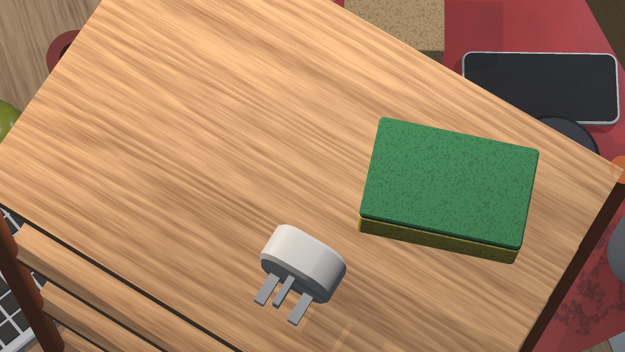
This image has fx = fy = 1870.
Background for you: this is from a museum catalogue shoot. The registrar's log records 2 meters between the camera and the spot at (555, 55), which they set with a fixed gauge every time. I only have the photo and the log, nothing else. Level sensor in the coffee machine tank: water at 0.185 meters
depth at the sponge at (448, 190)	1.213 meters
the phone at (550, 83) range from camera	1.99 meters
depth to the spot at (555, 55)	2 meters
